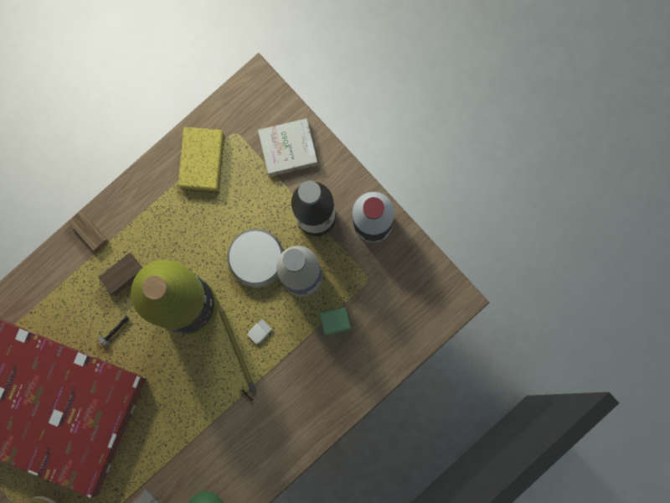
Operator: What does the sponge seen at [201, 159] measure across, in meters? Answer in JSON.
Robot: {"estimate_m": 0.06}
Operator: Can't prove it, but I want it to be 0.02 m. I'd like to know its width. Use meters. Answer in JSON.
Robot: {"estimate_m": 0.06}
